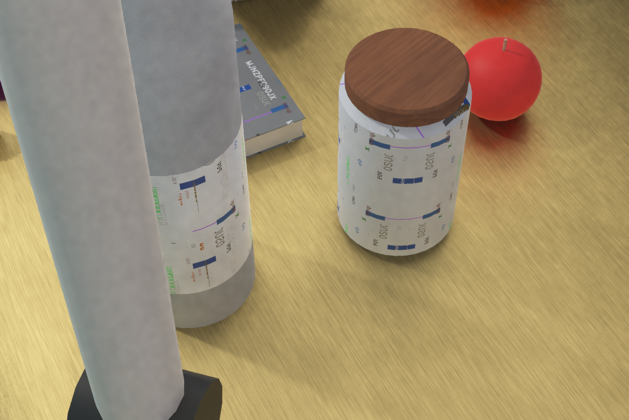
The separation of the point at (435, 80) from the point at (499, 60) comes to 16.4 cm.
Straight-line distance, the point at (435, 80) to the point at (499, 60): 16.4 cm.
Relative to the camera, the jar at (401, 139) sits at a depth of 68.5 cm.
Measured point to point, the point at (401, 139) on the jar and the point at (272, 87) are 21.6 cm apart.
